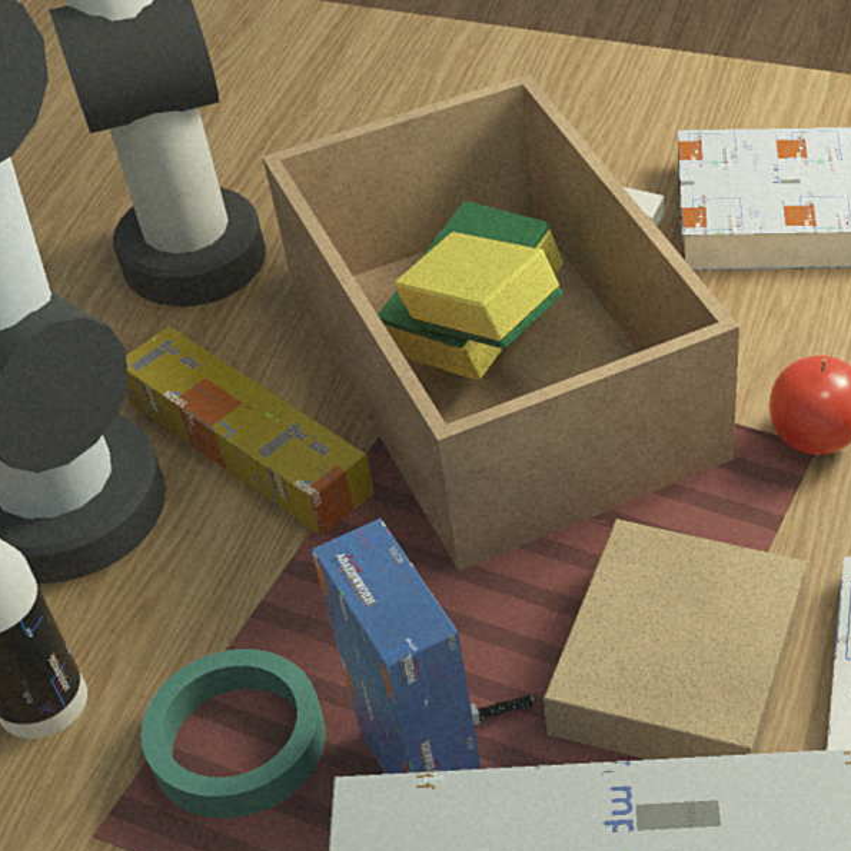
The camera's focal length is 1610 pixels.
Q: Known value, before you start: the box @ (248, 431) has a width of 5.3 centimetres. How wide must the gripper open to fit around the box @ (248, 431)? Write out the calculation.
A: True size ≈ 5.3 cm (given)
Answer: 5.3 cm
